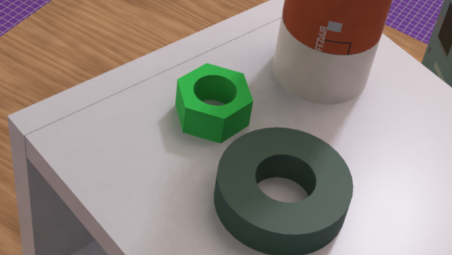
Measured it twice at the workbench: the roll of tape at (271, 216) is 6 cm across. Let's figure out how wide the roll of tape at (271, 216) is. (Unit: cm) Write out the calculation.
Physical size: about 6.0 cm, as given
No estimate is needed, so the answer is 6.0 cm.
